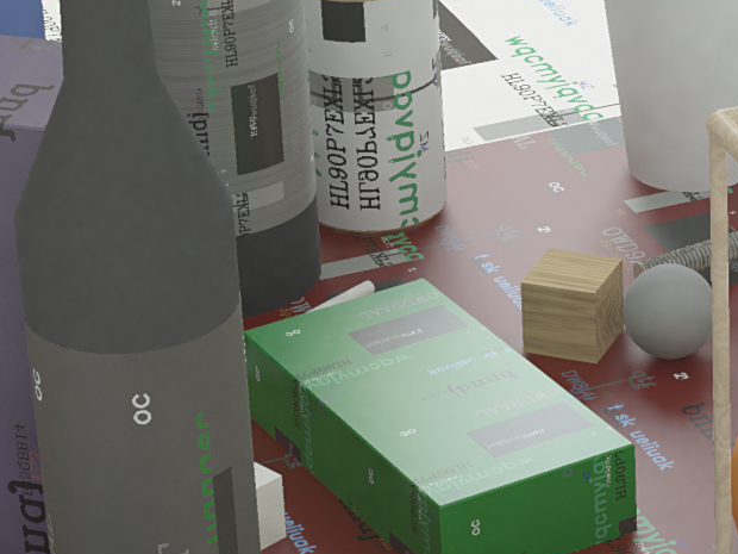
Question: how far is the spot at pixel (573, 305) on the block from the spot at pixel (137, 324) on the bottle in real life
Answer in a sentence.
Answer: Going straight from the spot at pixel (137, 324) on the bottle to the spot at pixel (573, 305) on the block covers 0.33 m.

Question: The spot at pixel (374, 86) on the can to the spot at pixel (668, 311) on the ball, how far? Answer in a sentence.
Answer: As the crow flies, the spot at pixel (374, 86) on the can to the spot at pixel (668, 311) on the ball is 0.19 m.

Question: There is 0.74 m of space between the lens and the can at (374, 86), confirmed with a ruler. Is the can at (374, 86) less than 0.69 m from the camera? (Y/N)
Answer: N

